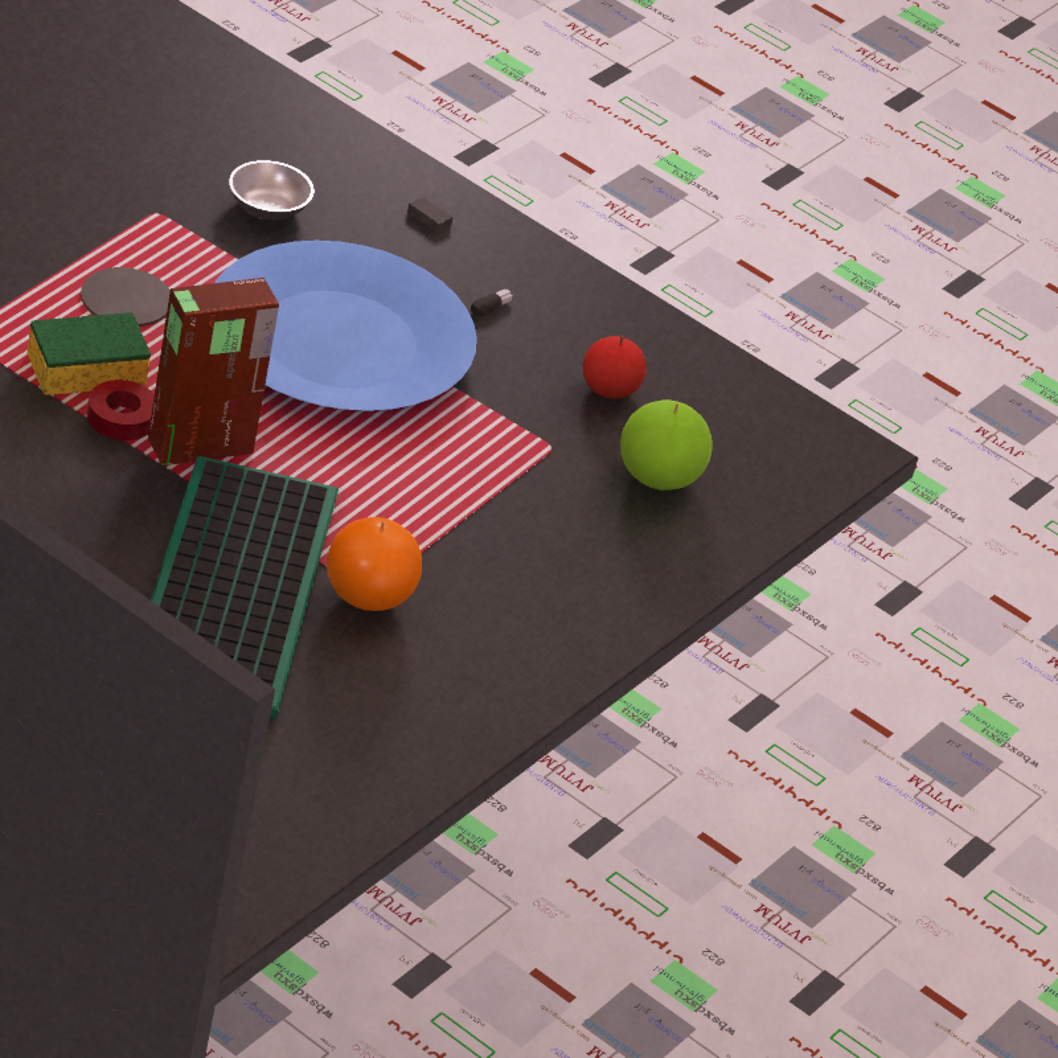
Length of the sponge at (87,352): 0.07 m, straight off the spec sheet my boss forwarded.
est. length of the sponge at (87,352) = 0.07 m
